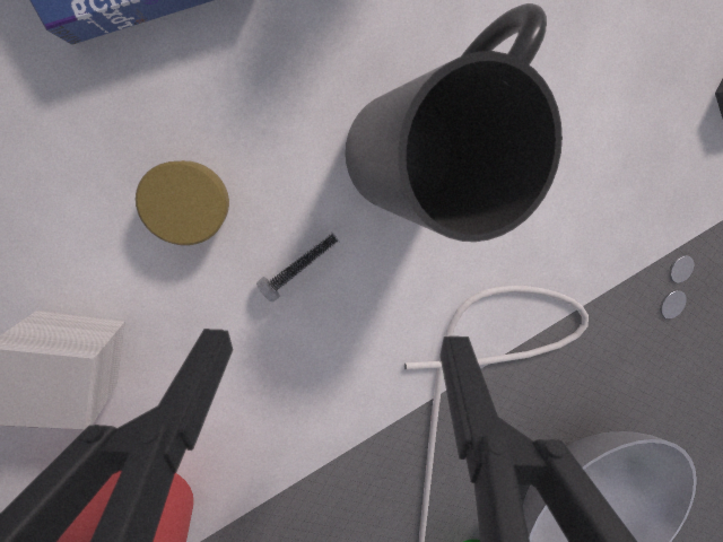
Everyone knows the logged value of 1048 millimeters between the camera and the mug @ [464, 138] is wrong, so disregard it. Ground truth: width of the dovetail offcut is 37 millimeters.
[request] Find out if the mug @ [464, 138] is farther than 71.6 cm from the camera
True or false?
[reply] False
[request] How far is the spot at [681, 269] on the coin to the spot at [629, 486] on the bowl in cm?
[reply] 20.6 cm
